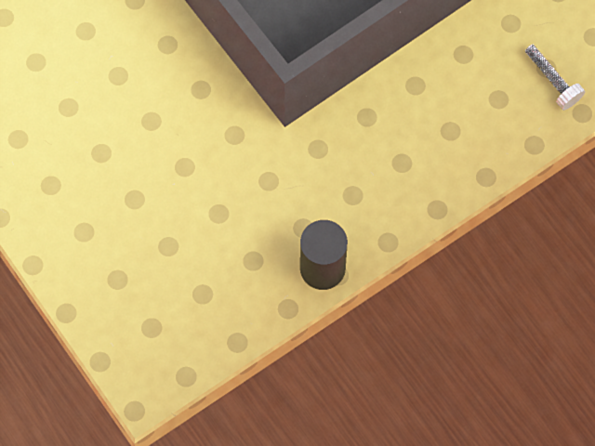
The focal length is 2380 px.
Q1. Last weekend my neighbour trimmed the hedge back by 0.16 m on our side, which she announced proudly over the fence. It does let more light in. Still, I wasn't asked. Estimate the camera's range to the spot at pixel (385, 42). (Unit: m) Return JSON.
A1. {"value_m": 1.6}

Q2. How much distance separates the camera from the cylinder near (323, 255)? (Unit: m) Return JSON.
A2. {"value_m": 1.5}

